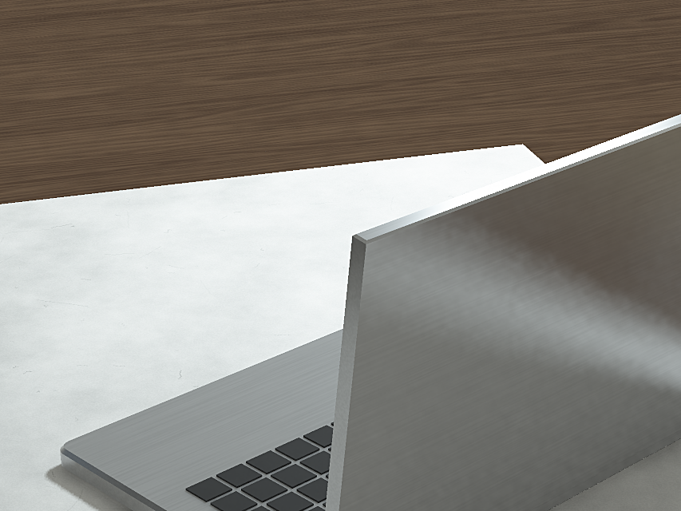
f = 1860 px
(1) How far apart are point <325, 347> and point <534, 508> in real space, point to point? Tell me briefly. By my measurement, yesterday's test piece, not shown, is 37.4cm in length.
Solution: Close to 19.7cm.
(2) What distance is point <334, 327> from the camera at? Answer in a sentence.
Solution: Its depth is about 109.4cm.
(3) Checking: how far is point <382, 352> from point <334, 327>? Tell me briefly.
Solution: About 34.5cm, straight-line.
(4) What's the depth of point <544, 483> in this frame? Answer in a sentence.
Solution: It's about 88.3cm away.
